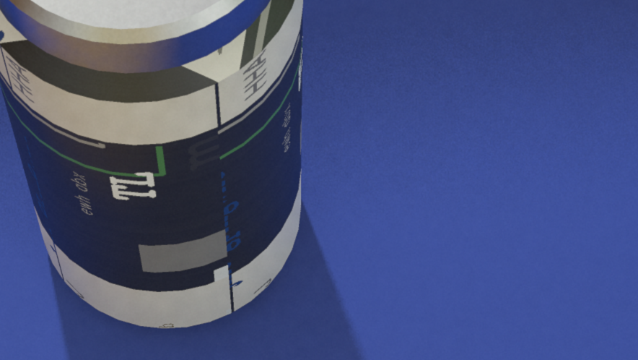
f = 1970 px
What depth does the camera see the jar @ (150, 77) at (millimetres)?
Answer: The jar @ (150, 77) sits about 370 mm away.
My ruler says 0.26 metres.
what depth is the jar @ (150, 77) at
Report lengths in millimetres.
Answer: Based on your figure, 260 mm.
